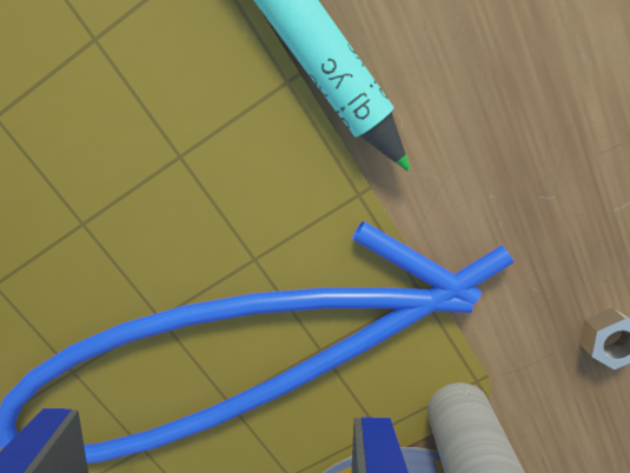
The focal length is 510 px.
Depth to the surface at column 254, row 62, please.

roughly 14.6 cm

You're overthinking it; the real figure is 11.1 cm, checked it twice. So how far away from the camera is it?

11.1 cm

